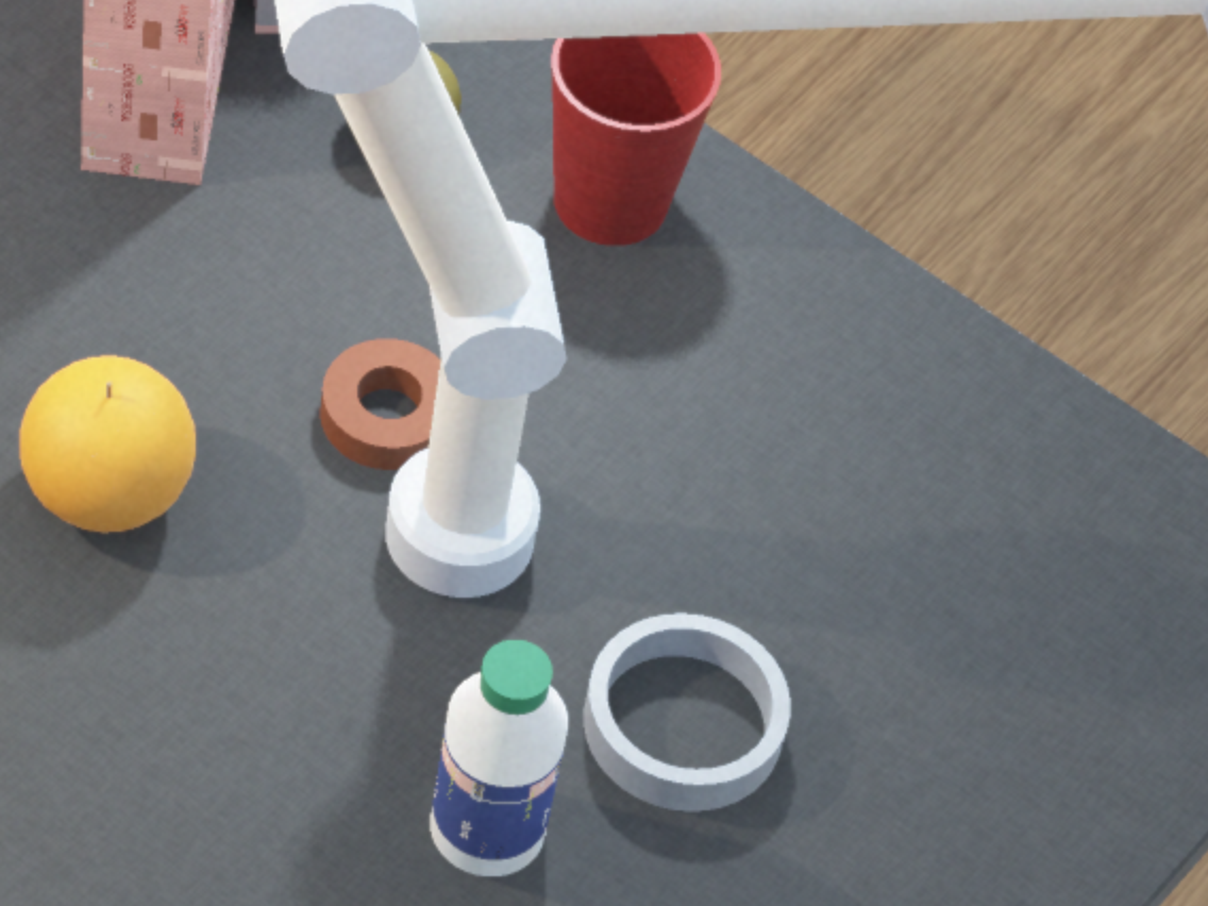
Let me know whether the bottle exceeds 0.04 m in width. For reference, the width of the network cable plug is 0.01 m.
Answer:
yes
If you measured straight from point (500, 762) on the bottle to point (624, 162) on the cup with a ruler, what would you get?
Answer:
0.36 m
